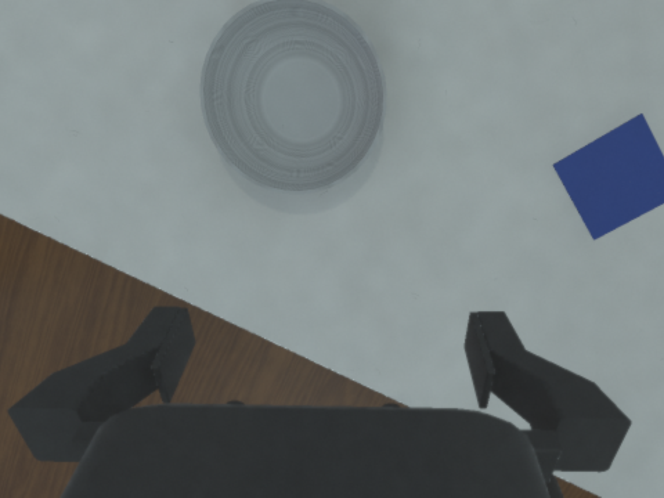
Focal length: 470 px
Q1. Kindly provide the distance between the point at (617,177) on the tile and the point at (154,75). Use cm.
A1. As the crow flies, the point at (617,177) on the tile to the point at (154,75) is 41cm.

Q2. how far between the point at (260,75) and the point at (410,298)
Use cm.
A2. As the crow flies, the point at (260,75) to the point at (410,298) is 24.1cm.

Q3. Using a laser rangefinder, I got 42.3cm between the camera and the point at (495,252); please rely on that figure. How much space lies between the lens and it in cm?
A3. The camera is separated from the point at (495,252) by 42.3cm.

